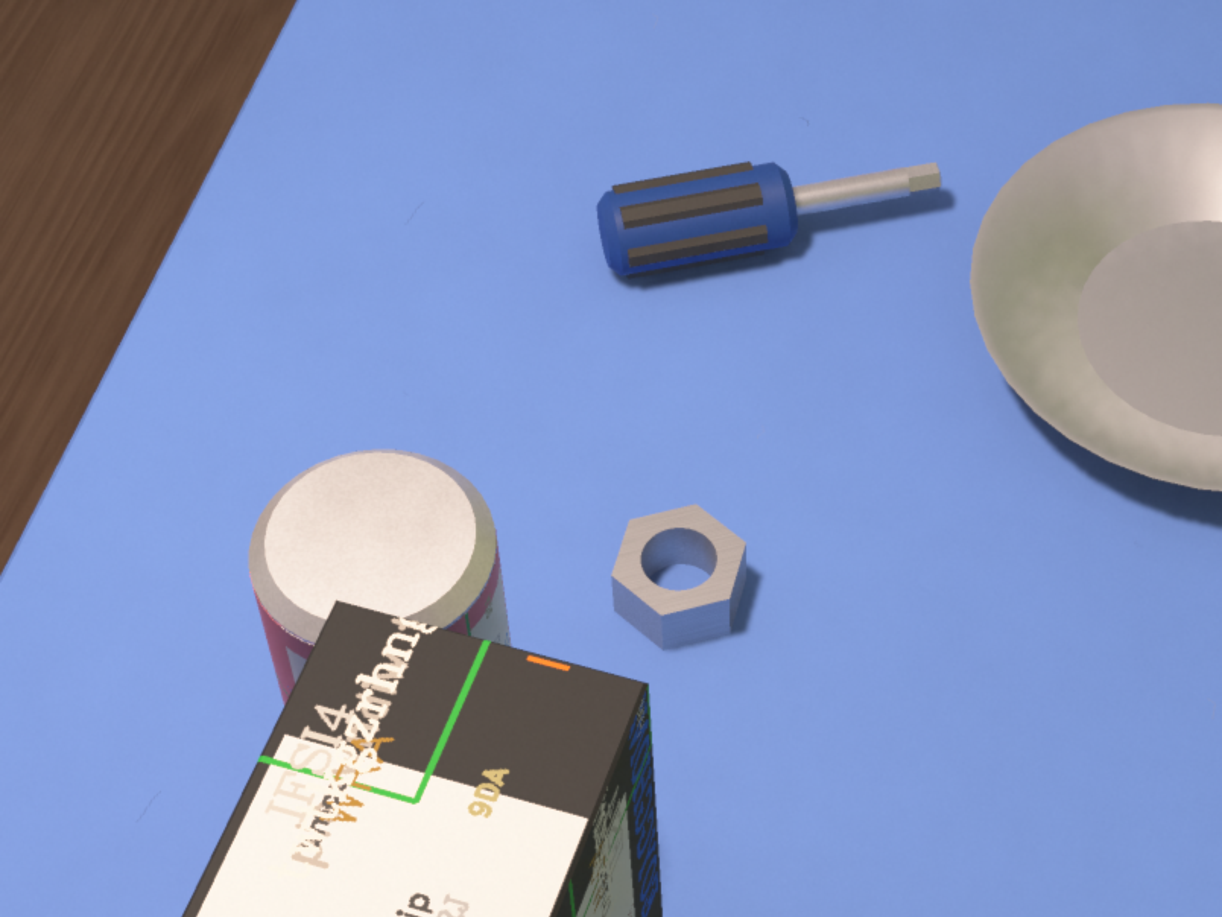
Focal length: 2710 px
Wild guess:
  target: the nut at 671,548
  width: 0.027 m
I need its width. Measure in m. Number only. 0.036
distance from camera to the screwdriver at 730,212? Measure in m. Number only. 0.78
